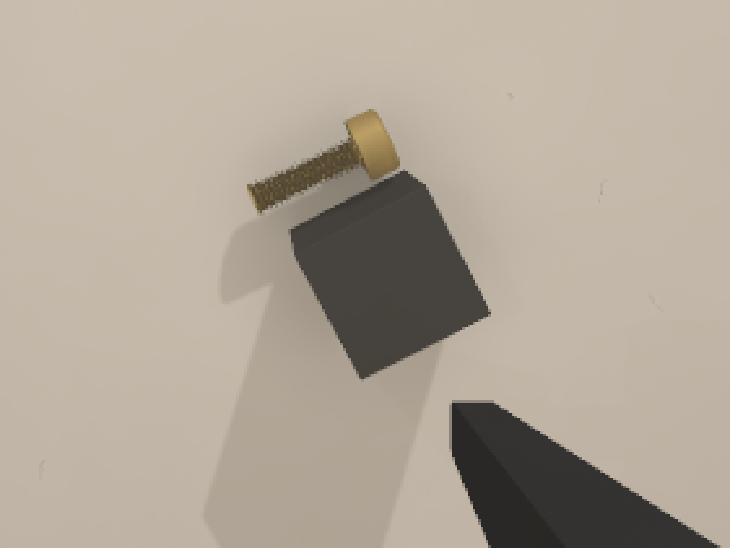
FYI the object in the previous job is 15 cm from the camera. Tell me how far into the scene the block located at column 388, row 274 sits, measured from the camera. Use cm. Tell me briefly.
29.9 cm or so.

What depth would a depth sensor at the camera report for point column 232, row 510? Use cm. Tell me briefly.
36 cm.

